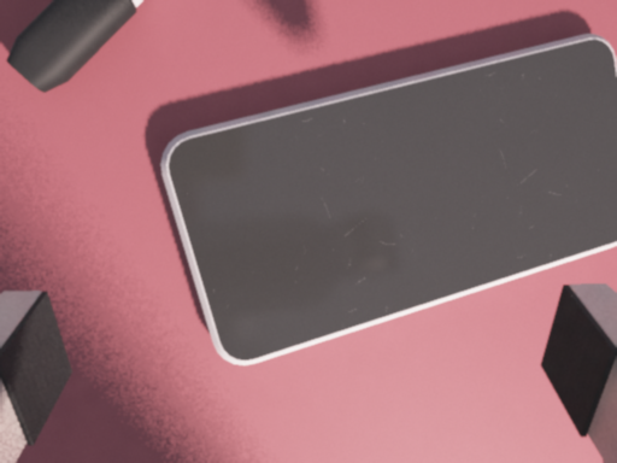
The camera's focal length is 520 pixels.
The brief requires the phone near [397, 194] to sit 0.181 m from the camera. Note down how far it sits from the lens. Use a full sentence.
In camera coordinates, the phone near [397, 194] has a depth of 0.155 m.

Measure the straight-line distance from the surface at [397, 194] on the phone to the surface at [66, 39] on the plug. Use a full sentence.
Taking depth into account, the surface at [397, 194] on the phone and the surface at [66, 39] on the plug are 0.096 m apart.

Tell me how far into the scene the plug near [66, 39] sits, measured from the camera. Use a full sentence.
The scene depth at the plug near [66, 39] is 0.126 m.

